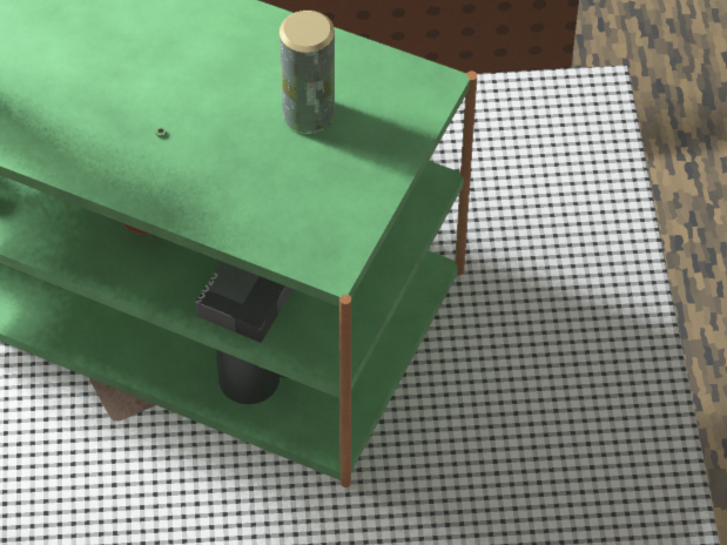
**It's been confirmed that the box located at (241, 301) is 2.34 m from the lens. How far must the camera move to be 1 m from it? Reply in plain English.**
That comes to 1.34 m.

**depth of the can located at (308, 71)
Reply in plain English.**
The depth of the can located at (308, 71) is 2.21 m.

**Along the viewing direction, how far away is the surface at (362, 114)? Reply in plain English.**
The range from the camera to the surface at (362, 114) is 2.31 m.

